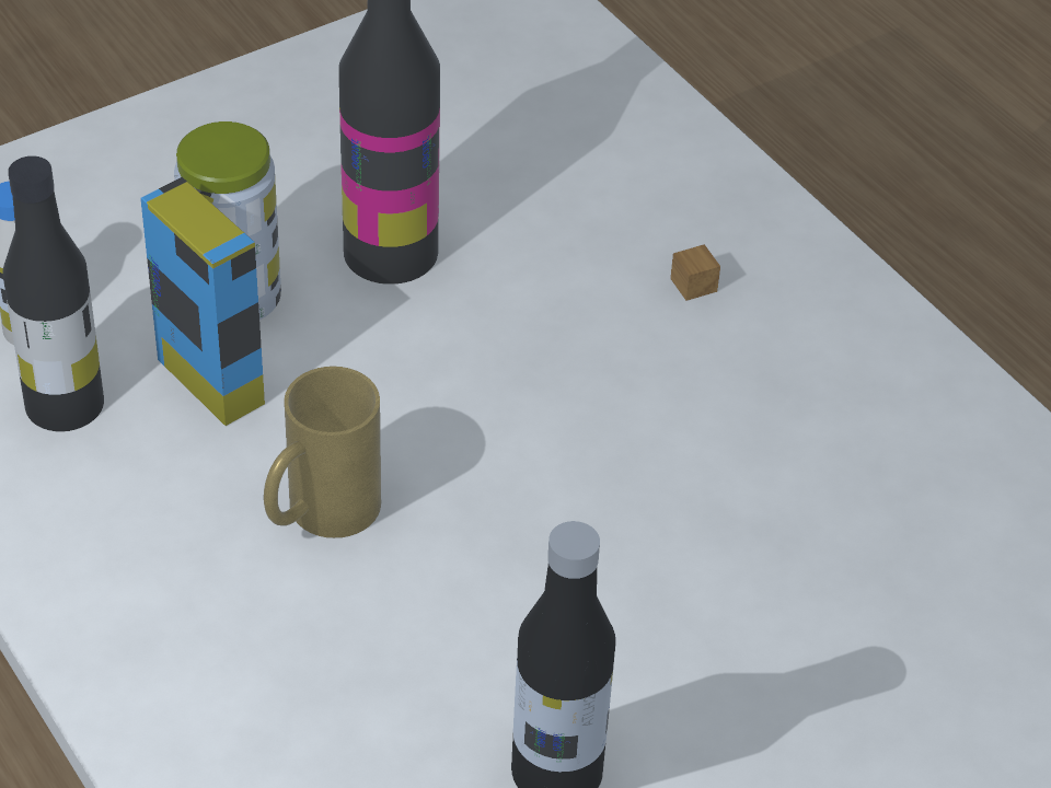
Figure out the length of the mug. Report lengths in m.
0.12
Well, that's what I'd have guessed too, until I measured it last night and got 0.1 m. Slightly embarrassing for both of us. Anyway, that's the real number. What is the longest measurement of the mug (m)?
0.1
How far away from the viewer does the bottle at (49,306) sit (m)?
1.39
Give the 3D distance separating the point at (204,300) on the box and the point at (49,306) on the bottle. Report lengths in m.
0.09
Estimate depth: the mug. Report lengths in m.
1.35
